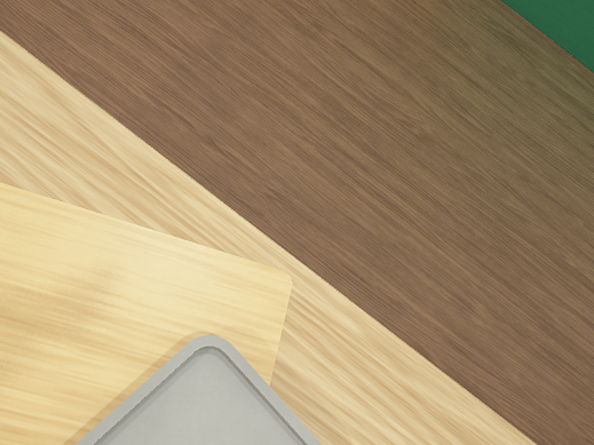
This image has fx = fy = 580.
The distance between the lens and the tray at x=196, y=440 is 39.1 centimeters.
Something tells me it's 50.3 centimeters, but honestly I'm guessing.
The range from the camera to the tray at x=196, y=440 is 39.1 centimeters.
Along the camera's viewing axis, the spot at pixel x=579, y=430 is 134 centimeters out.
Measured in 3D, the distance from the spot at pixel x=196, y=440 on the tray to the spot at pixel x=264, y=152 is 100.7 centimeters.
